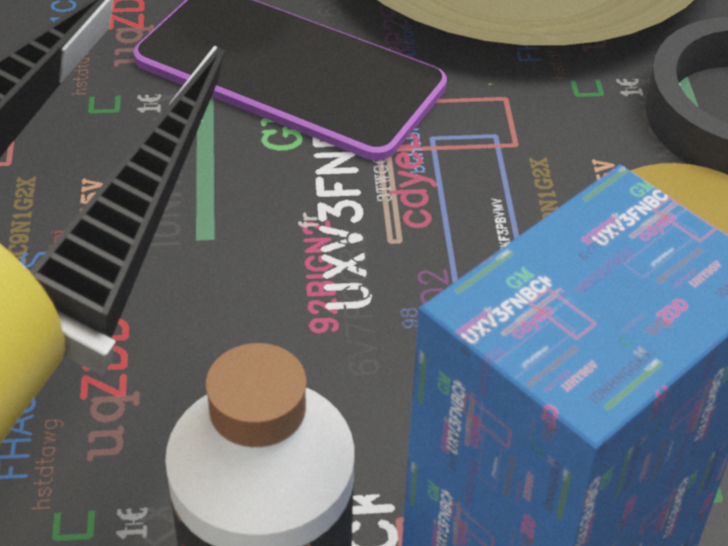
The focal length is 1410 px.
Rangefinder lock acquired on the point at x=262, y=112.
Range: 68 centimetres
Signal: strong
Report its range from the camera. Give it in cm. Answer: 68 centimetres.
